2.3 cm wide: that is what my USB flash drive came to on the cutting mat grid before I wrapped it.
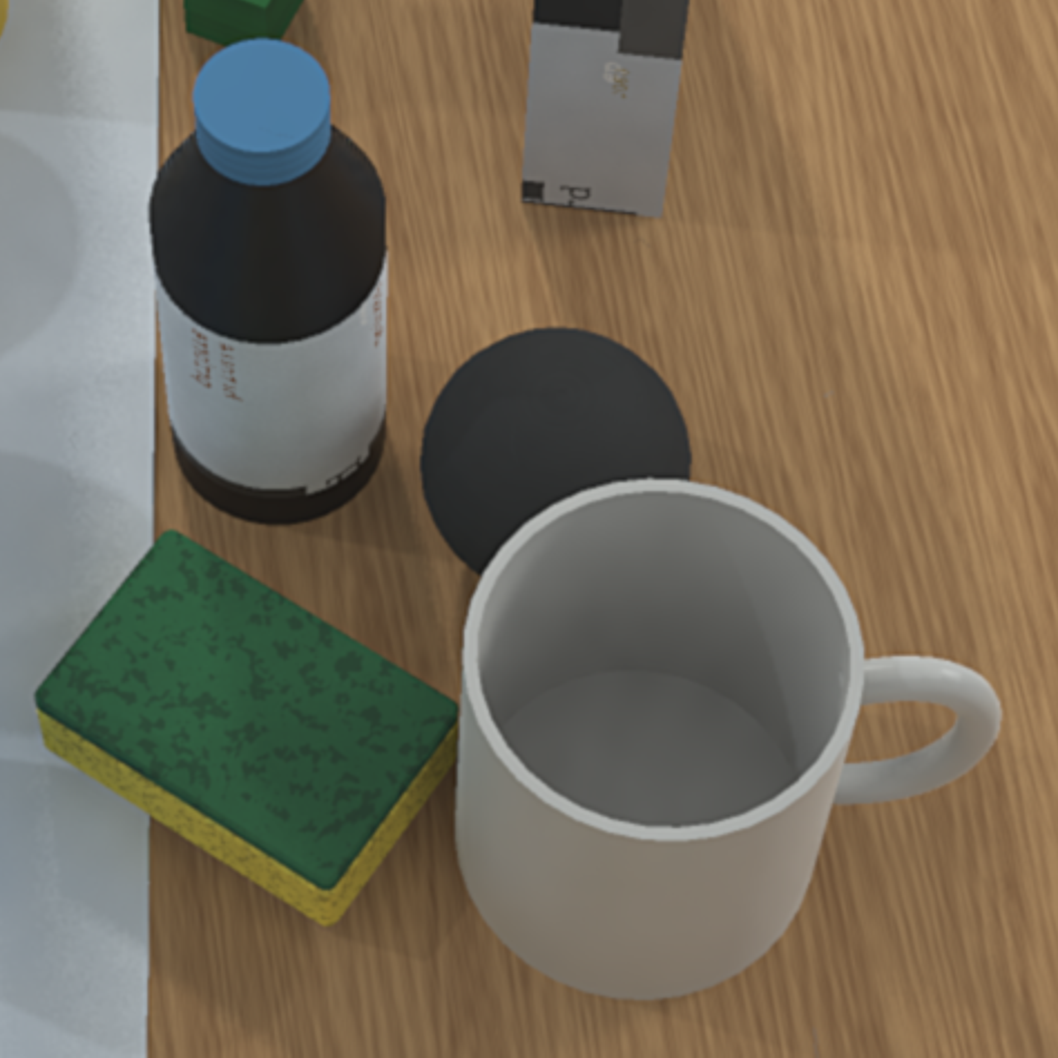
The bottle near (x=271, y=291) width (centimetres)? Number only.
5.3
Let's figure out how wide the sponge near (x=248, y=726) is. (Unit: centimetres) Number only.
6.1
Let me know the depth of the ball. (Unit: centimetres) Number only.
82.3
